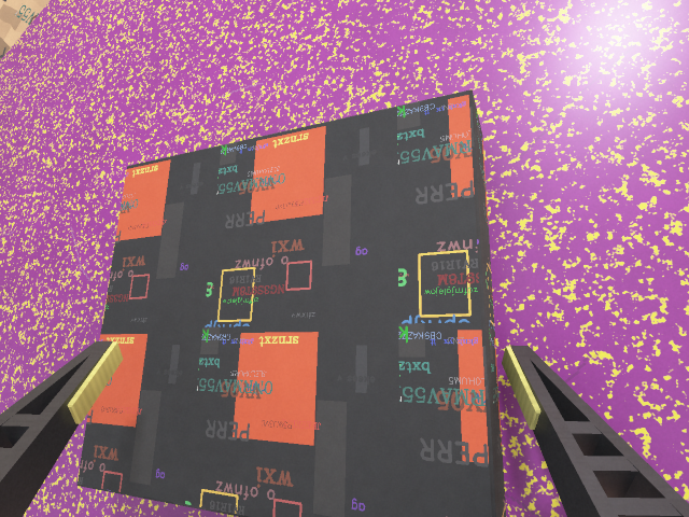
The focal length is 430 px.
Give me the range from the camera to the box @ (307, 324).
Roughly 4.5 inches.
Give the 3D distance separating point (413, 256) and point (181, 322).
The distance is about 2.9 inches.
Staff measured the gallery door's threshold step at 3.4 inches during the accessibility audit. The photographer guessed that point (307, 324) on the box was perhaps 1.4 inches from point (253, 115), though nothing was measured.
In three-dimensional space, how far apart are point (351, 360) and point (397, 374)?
I'd say 0.5 inches.
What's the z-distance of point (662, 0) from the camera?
It's roughly 4.9 inches from the lens.
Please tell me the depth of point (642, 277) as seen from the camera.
Roughly 4.3 inches from the viewpoint.
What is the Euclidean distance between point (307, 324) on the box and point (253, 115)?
Estimated: 4 inches.
